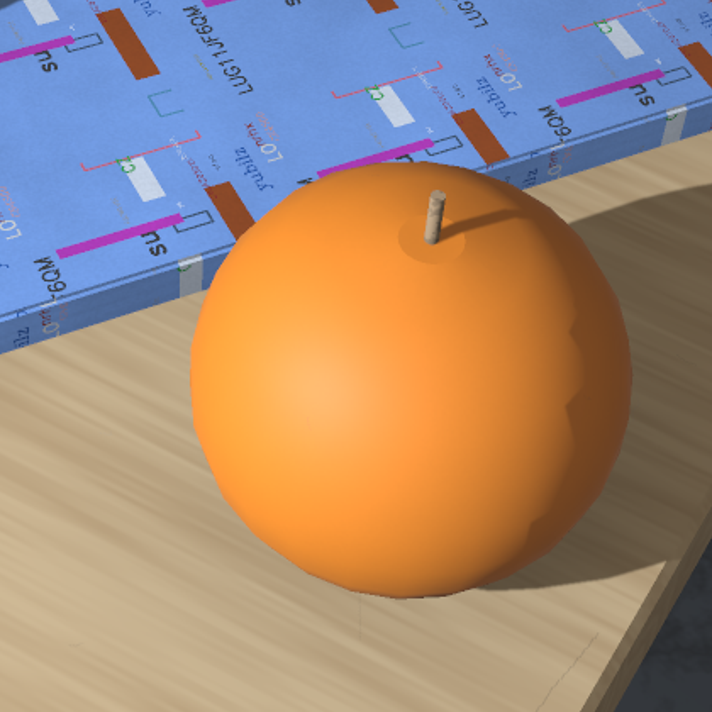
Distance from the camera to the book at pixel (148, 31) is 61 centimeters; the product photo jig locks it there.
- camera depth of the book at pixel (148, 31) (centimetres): 61
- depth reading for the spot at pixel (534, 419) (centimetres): 45
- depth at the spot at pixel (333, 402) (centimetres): 45
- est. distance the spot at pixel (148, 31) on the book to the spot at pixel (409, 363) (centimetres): 20
